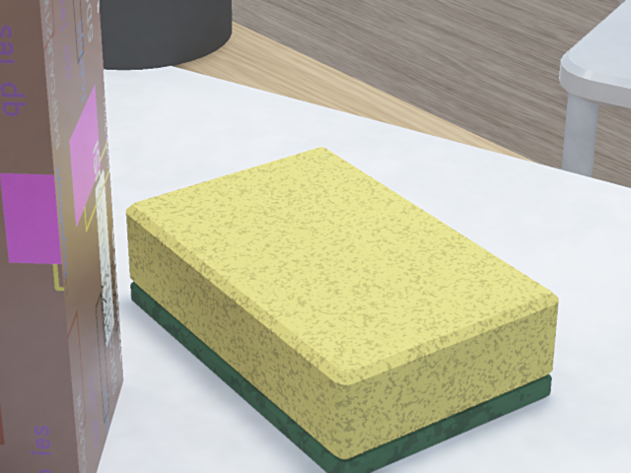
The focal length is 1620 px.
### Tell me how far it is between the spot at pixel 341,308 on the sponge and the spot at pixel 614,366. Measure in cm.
8.1

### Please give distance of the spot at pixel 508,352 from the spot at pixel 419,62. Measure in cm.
223.2

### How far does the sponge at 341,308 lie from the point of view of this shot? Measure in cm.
38.9

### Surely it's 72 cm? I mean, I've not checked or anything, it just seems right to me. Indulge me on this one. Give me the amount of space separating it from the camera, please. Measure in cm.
38.9

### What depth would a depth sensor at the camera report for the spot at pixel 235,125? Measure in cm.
55

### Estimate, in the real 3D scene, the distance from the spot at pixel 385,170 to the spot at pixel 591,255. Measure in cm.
8

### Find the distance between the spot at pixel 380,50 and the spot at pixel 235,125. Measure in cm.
211.3

